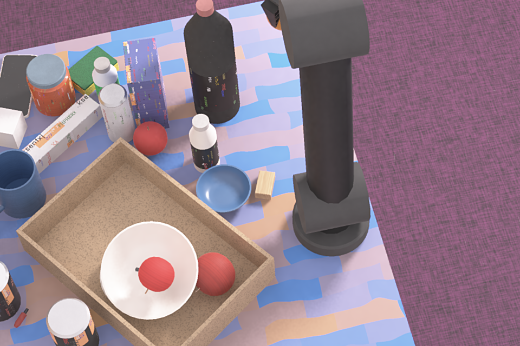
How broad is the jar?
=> 0.08 meters
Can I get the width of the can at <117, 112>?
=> 0.05 meters
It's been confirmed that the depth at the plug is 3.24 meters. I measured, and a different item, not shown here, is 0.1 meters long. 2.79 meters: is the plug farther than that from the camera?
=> yes
